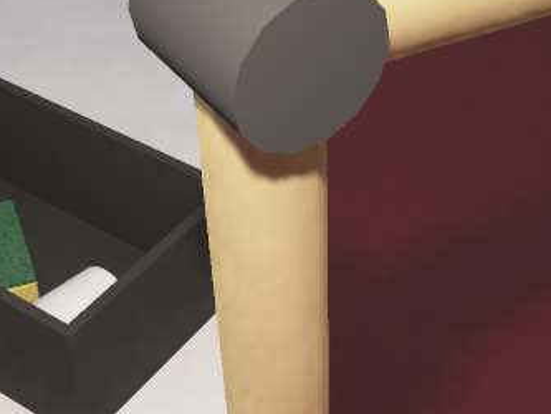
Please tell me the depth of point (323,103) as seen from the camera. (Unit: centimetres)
40.7 centimeters
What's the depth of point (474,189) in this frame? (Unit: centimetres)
222.8 centimeters
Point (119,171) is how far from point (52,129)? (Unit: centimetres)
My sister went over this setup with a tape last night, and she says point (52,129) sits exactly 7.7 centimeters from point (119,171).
7.7 centimeters
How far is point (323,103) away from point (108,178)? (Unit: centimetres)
62.4 centimeters
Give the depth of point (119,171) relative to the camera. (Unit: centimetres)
99.3 centimeters
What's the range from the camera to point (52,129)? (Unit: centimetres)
101.8 centimeters
